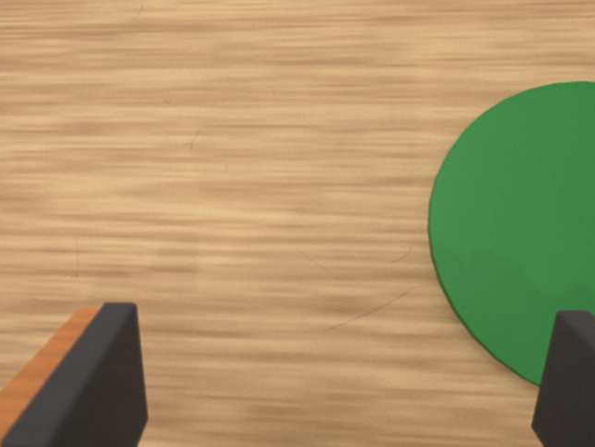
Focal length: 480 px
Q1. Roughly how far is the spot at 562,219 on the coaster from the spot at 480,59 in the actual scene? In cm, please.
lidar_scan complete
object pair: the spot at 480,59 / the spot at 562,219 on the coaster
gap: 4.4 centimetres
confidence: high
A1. 4.4

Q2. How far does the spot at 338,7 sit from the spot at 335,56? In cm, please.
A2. 1.4

